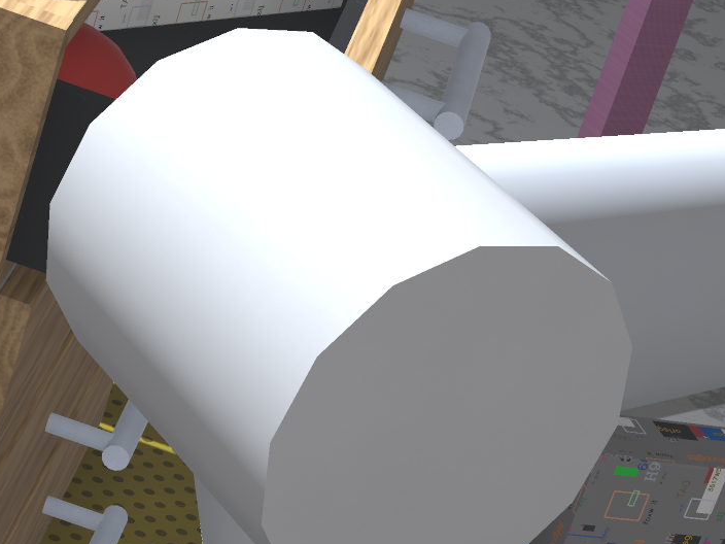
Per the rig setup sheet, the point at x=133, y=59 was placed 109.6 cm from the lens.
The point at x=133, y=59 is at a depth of 109.6 cm.
